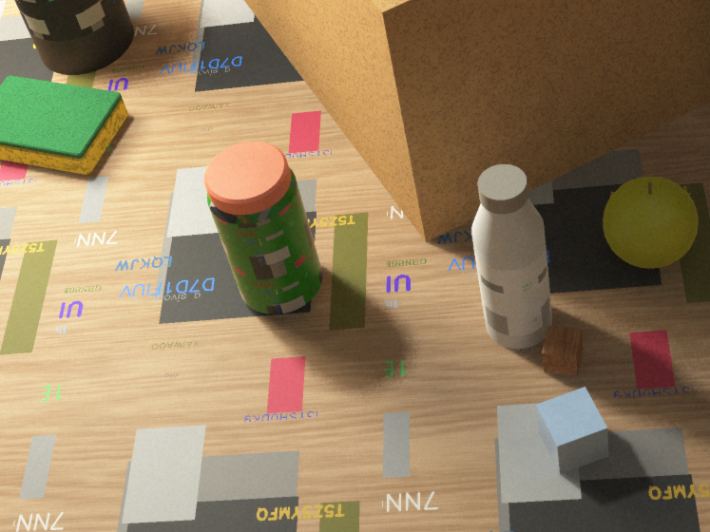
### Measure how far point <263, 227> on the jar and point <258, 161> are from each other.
They're about 4.5 cm apart.

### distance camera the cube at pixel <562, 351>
Roughly 88.5 cm from the viewpoint.

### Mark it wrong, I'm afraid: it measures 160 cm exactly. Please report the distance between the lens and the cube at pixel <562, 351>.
The camera is 160 cm from the cube at pixel <562, 351>.

